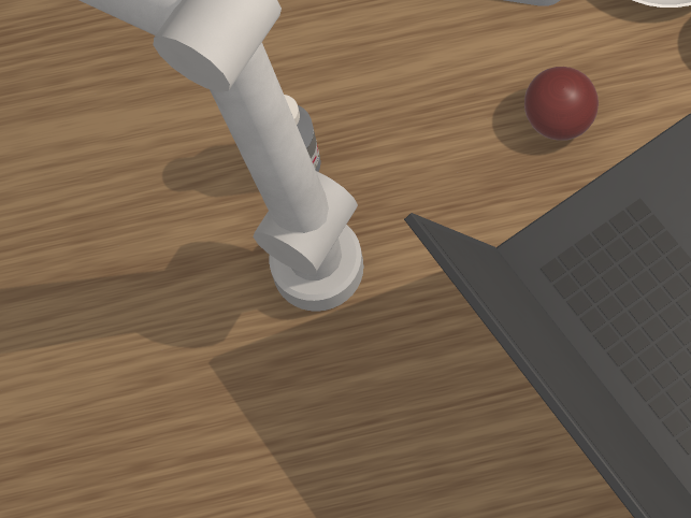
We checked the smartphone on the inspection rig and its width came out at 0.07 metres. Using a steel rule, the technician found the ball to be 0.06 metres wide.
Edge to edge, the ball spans 0.06 metres.
